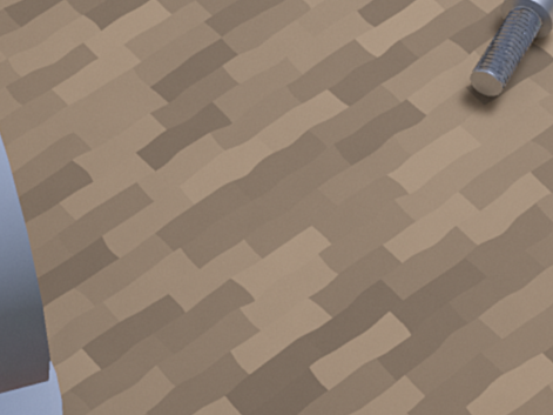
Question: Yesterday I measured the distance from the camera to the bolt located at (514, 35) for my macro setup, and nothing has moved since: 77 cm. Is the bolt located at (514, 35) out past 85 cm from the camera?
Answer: no

